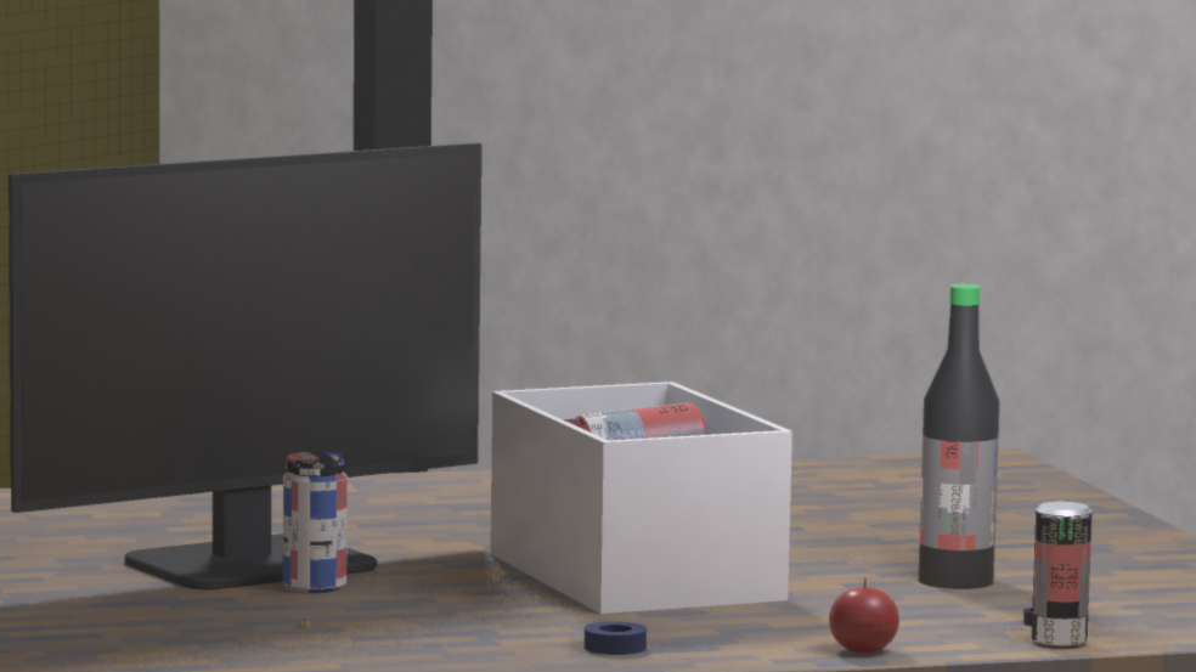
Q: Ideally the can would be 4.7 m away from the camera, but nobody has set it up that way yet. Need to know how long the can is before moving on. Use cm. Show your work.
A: Distance: about 475.1 cm
Opposite edges: (1058, 648), (1064, 502)
Apparent size = sqrt((1064 - 1058)^2 + (648 - 502)^2) = 146 px
Focal length: about 5020 px
Real size = distance * apparent size / focal length = 475.1 * 146 / 5020 = 13.8 cm
